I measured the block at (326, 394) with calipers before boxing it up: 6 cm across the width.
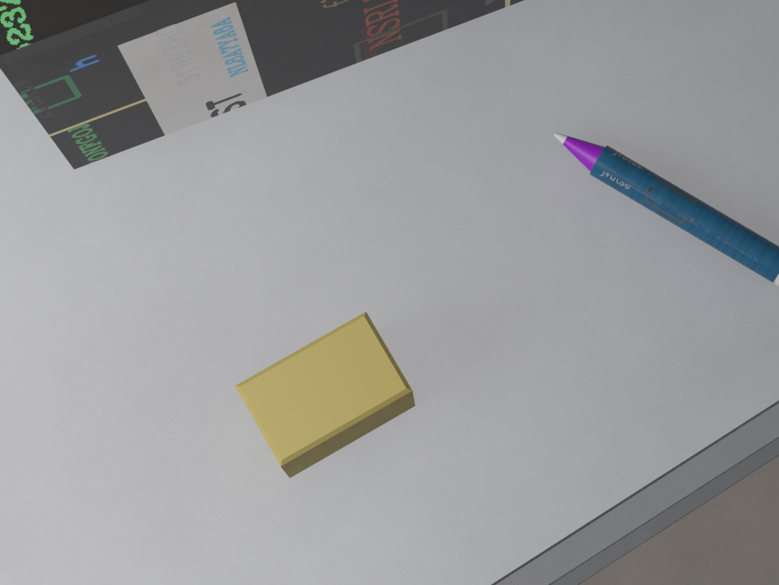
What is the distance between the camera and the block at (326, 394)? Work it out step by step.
Physical span ≈ 6.0 cm, as given
Endpoints: (262, 432), (392, 357)
Apparent span = √((392 - 262)² + (432 - 357)²) = 150 px
Focal length ≈ 1770 px
Depth = focal length × physical span / apparent span = 1770 × 6.0 / 150 = 70.8 cm
